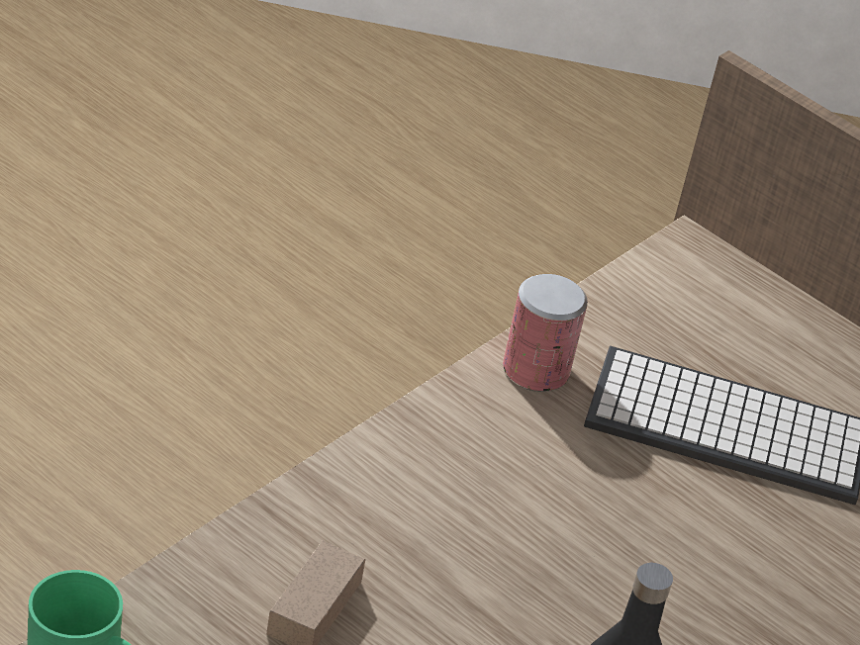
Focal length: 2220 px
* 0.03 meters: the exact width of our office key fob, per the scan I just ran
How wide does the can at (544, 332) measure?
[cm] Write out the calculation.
Depth ≈ 234.2 cm
Endpoints: (511, 325), (578, 340)
Size in the image = sqrt((578 - 511)^2 + (340 - 325)^2) = 69 px
Physical size = depth * size in the image / focal length = 234.2 * 69 / 2220 = 7.3 cm
